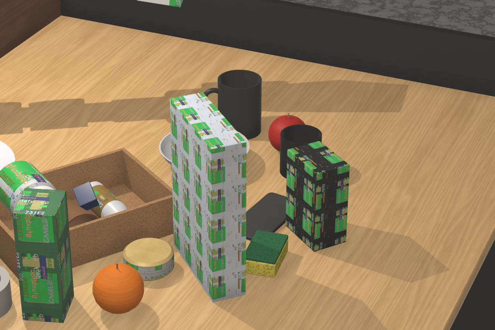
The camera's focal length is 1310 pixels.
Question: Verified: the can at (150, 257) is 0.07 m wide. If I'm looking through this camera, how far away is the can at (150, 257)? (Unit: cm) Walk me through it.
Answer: Physical span = 7.0 cm (given)
Edge pixels: (123, 260), (173, 258)
Apparent span = √((173 − 123)² + (260 − 258)²) = 50 px
Distance from the camera = focal length × physical span ÷ apparent span = 1310 × 7.0 ÷ 50 = 183.4 cm
